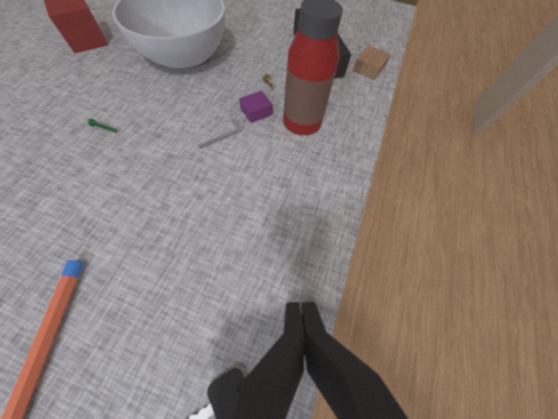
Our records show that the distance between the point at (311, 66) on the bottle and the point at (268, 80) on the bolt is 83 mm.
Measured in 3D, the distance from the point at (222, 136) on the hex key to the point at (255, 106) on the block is 36 mm.
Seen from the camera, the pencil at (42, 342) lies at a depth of 116 mm.
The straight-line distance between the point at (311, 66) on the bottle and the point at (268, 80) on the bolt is 83 mm.
